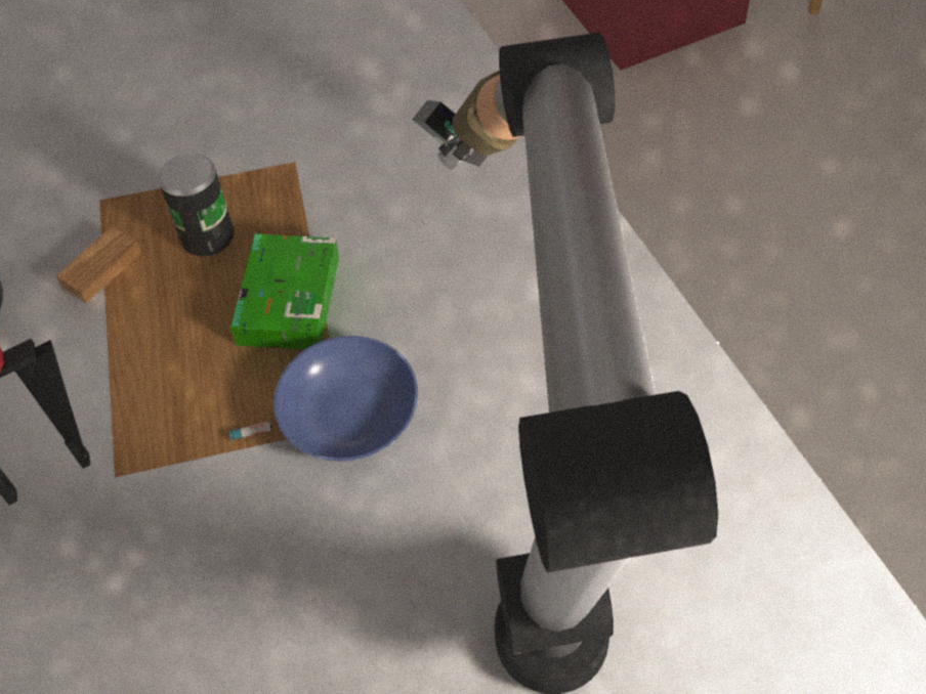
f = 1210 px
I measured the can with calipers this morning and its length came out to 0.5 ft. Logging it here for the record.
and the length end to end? 0.5 ft, as you mentioned.
